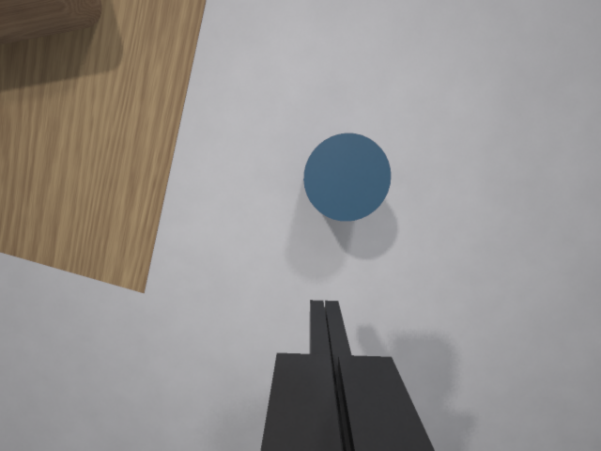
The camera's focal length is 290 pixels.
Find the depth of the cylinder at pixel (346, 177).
17.4 centimeters

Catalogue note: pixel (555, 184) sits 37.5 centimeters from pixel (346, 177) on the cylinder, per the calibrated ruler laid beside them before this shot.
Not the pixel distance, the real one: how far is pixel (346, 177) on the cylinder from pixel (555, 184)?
37.5 centimeters

